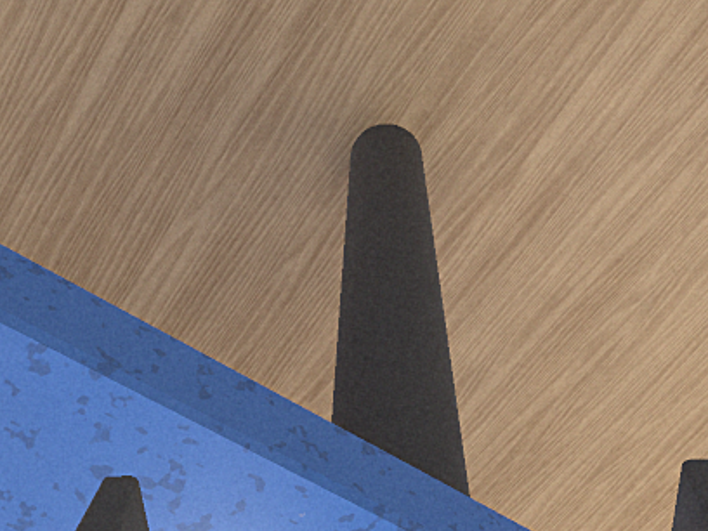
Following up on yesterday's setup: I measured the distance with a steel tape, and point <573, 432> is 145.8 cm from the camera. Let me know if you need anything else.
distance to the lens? 145.8 cm
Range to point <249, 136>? 124.3 cm
